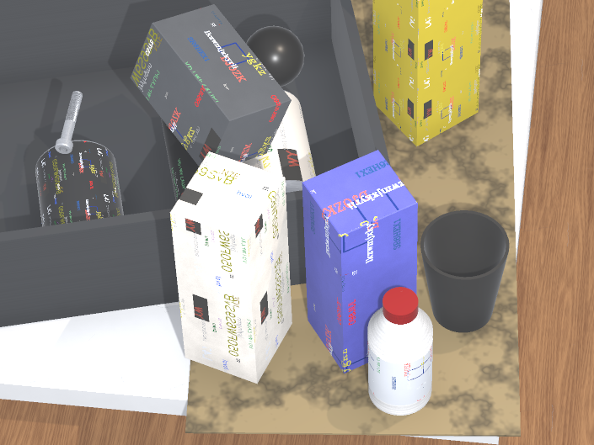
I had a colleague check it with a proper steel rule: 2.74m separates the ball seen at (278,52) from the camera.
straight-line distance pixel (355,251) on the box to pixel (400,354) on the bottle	0.12m
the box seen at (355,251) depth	2.5m
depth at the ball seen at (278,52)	2.74m
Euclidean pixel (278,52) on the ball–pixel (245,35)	0.17m
